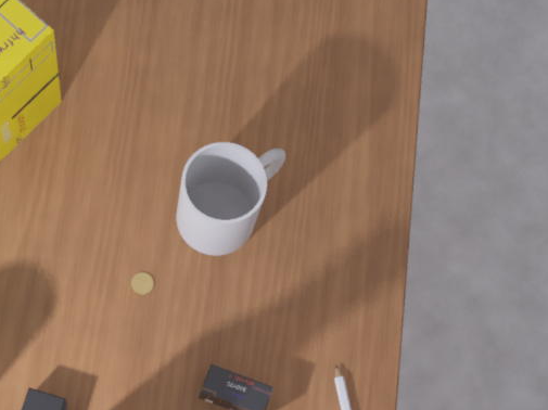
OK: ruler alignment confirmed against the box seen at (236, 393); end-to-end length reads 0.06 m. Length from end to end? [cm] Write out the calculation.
Real size = 6.0 cm (your figure)
So the length is 6.0 cm.
